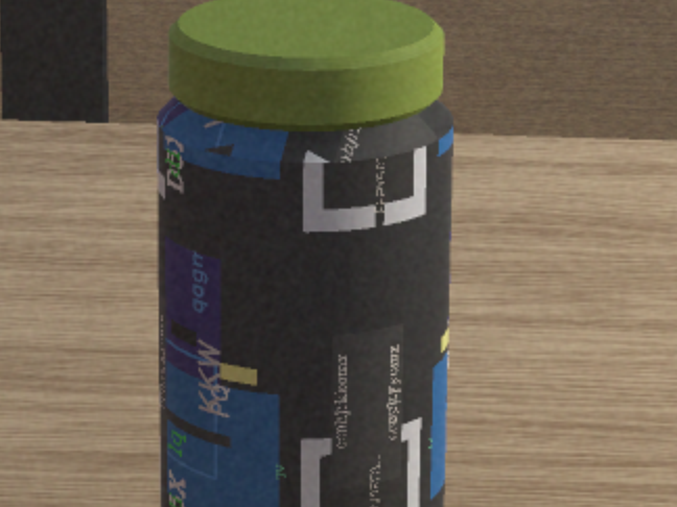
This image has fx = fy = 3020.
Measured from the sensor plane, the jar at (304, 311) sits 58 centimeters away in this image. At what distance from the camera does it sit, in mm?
The depth of the jar at (304, 311) is 580 millimeters.
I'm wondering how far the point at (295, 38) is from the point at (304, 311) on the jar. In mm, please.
Going straight from the point at (304, 311) on the jar to the point at (295, 38) covers 53 millimeters.
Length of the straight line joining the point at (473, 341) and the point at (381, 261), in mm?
Measured point to point, the point at (473, 341) and the point at (381, 261) are 193 millimeters apart.
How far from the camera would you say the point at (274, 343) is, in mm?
The point at (274, 343) sits 583 millimeters from the camera.
